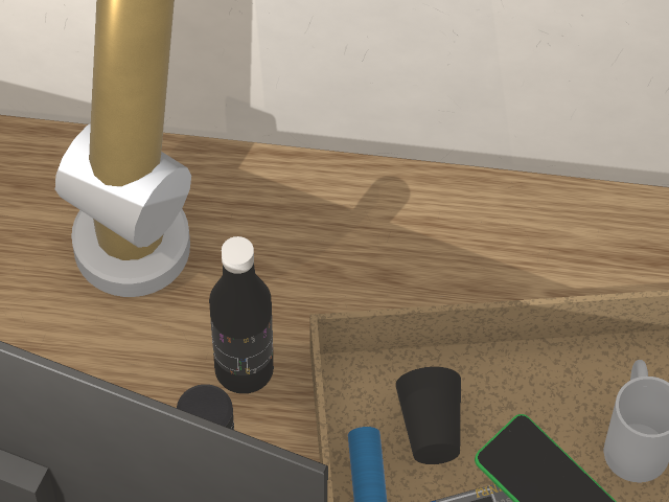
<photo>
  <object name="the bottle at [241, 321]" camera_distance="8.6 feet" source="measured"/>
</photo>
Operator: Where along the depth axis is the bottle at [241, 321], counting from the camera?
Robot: 8.6 feet.
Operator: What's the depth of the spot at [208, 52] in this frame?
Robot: Approx. 9.6 feet.
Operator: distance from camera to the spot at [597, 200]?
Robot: Approx. 9.6 feet.
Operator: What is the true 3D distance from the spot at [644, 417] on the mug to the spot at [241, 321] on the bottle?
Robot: Approx. 1.7 feet.
